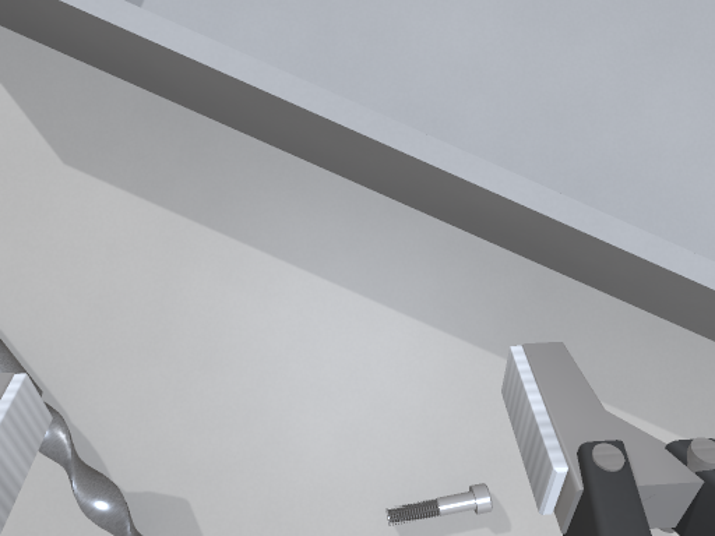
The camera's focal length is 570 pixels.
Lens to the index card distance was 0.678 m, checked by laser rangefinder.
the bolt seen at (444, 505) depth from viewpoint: 0.127 m
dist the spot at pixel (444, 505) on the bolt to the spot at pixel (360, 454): 0.022 m
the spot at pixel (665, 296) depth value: 0.12 m
